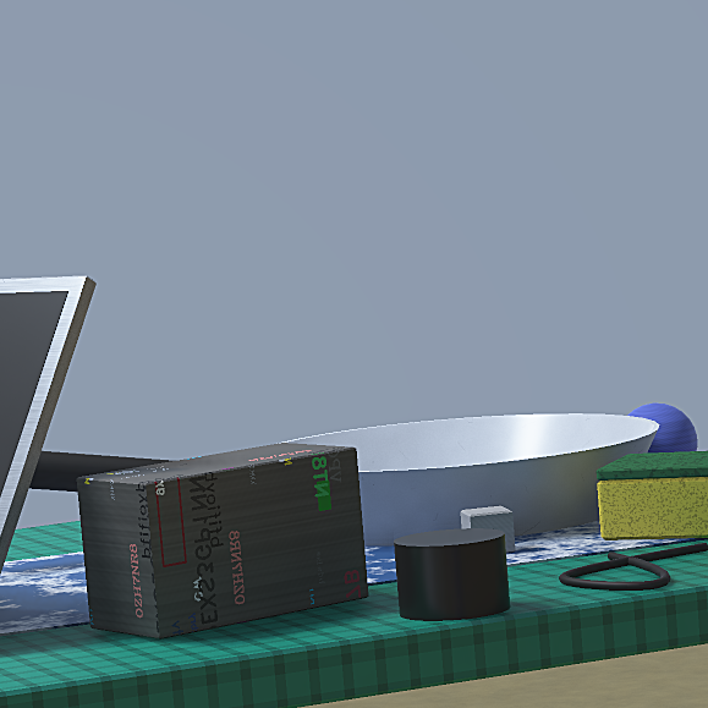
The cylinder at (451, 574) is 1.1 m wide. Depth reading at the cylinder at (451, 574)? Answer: roughly 1.6 m
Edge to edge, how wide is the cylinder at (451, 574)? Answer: 1.1 m can't be right. It looks like about 0.05 m.
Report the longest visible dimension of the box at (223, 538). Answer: roughly 0.14 m
